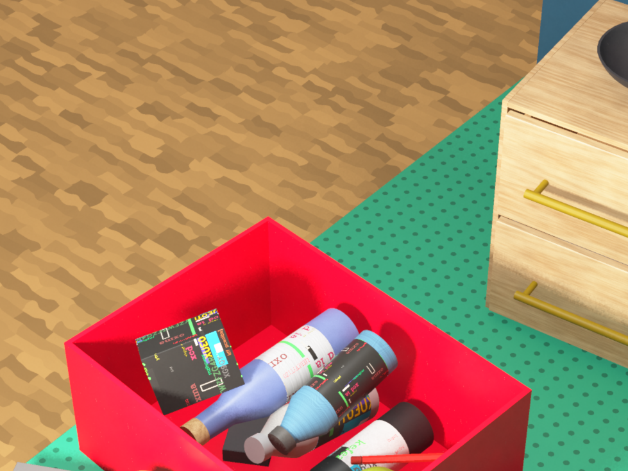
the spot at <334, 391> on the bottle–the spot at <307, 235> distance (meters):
1.4
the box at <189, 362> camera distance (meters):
1.7
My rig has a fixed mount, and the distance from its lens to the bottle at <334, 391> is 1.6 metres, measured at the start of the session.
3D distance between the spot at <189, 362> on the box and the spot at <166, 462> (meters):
0.1
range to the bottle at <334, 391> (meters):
1.6
